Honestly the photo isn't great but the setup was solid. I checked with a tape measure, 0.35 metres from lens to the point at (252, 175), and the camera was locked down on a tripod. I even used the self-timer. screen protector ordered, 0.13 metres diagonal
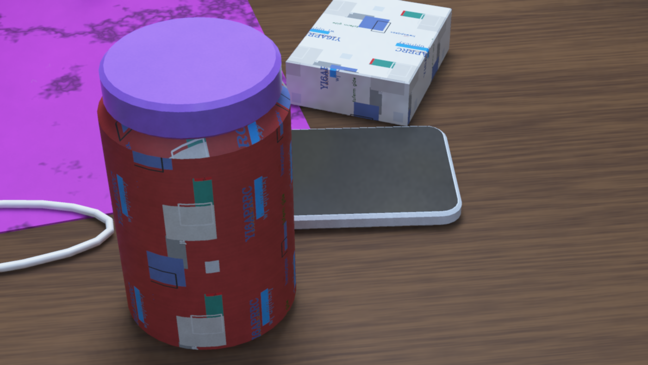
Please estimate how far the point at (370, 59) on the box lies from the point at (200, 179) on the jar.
0.19 metres
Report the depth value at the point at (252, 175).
0.35 metres
